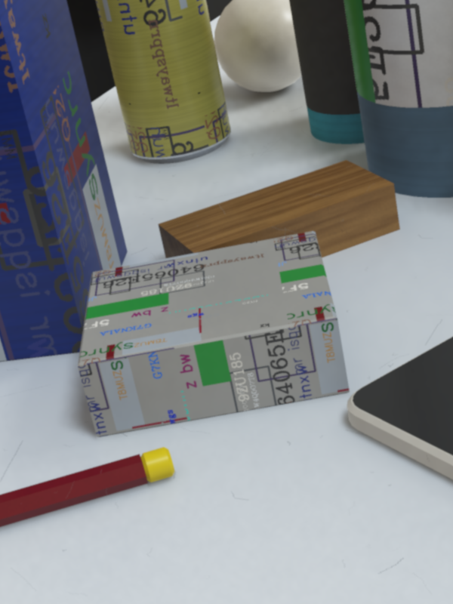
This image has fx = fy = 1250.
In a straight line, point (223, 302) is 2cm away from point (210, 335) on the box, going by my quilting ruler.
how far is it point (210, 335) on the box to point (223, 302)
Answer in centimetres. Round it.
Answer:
I get 2cm.
